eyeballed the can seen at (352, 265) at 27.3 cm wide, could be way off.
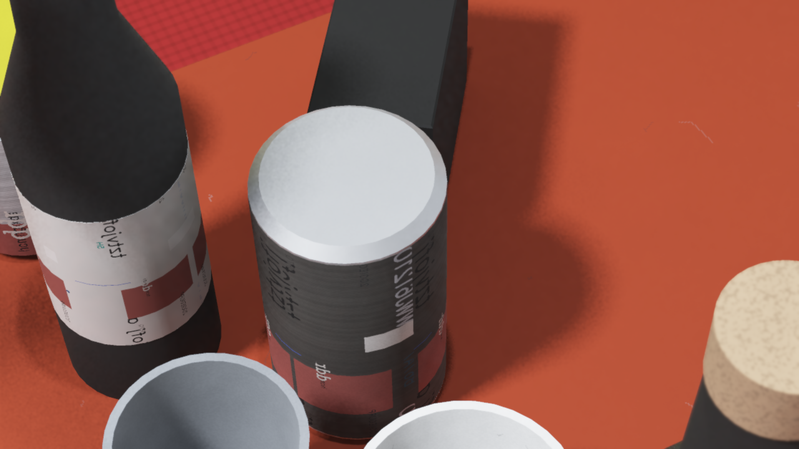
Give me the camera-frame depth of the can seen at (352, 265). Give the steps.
Real size ≈ 6.4 cm
Opposite edges: (258, 272), (446, 272)
Apparent size = 446 − 258 = 188 px
Focal length ≈ 1770 px
Depth = focal length × real size ÷ apparent size = 1770 × 6.4 ÷ 188 = 60.3 cm
